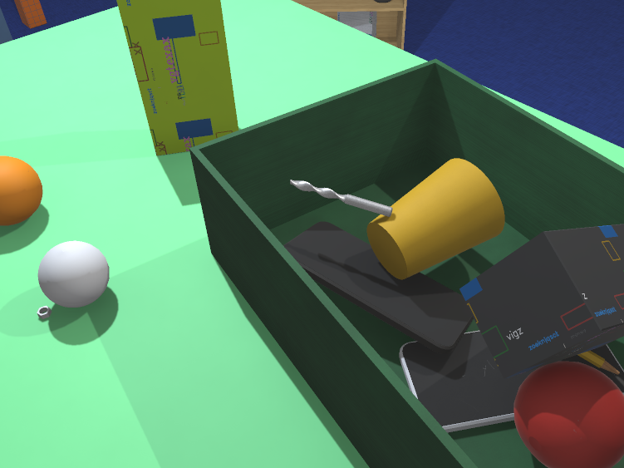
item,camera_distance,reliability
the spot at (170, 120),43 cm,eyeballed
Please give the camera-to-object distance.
66.9 cm
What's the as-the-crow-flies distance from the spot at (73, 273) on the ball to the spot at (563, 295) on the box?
36.9 cm
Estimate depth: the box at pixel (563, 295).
35.1 cm
